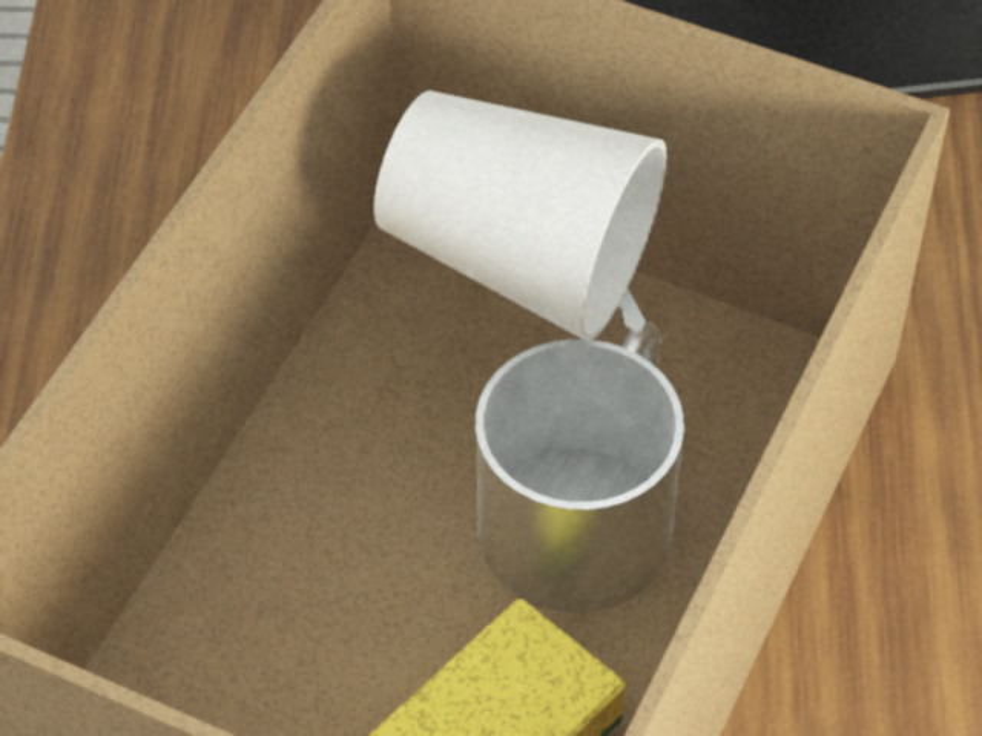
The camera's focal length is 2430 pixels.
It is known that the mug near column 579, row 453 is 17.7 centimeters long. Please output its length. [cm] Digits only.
17.7
